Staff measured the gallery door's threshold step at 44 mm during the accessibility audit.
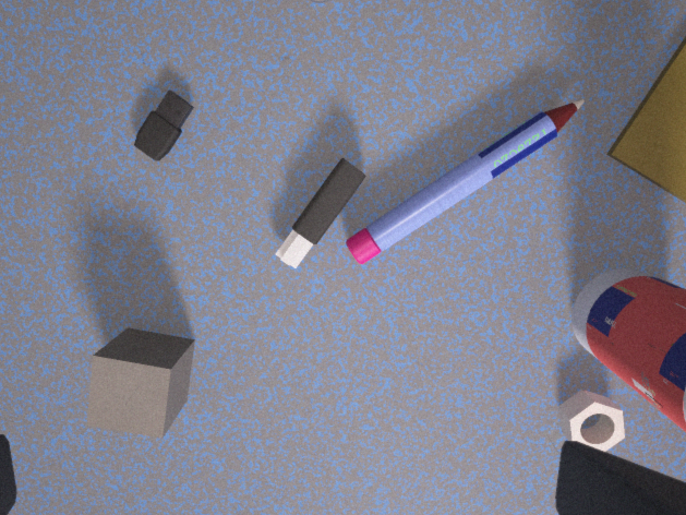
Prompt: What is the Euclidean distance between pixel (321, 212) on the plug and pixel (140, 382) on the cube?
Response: 110 mm.

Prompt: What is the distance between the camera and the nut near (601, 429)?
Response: 248 mm.

